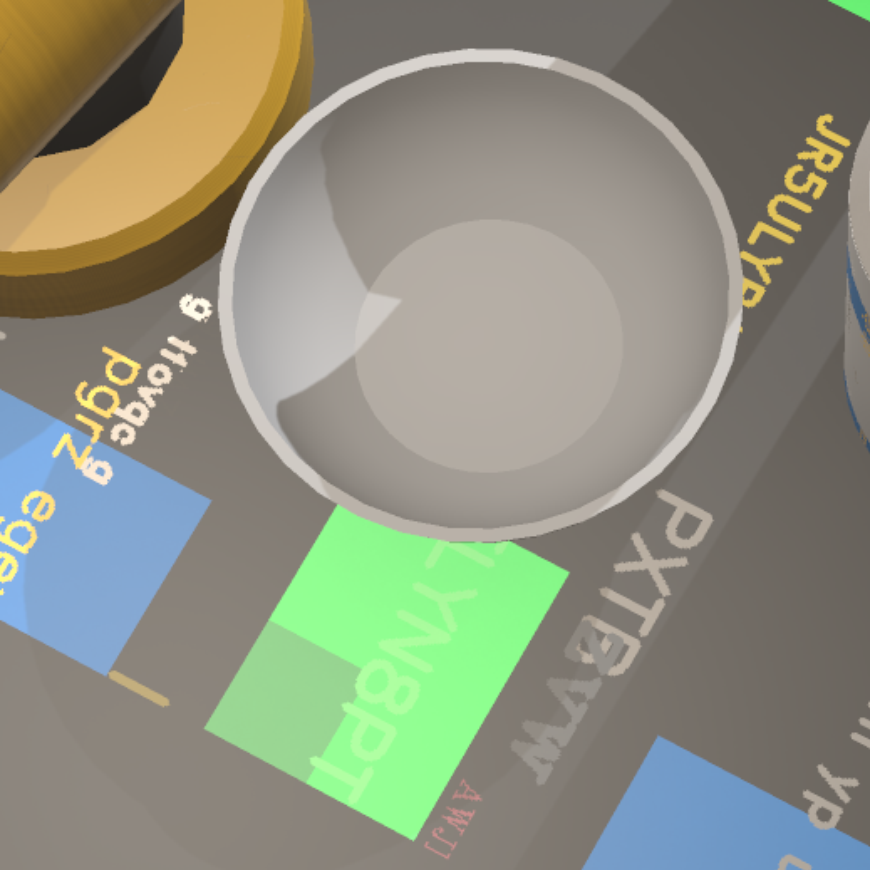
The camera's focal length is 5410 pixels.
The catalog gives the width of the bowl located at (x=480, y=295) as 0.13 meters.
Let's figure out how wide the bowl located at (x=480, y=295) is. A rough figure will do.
0.13 meters.
